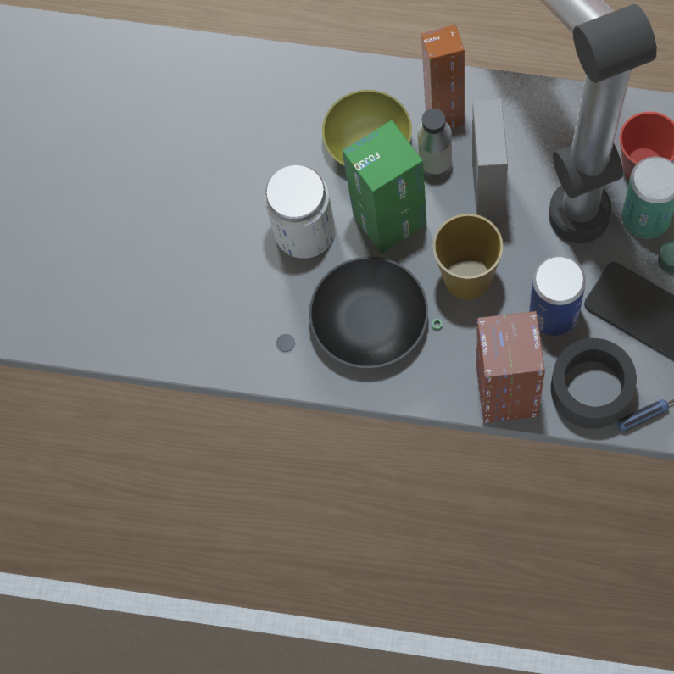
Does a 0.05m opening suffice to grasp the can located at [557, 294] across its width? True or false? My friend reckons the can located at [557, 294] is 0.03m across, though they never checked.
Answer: false
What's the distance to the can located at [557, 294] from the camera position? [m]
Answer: 1.89
